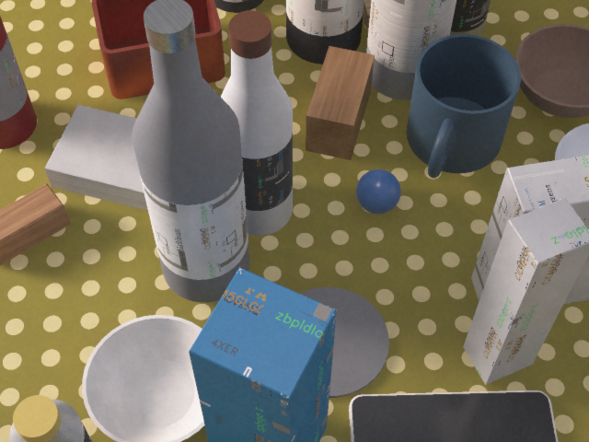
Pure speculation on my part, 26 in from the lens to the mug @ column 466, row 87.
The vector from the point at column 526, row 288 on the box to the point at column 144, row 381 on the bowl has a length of 12.5 in.
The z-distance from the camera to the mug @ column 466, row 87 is 36 in.
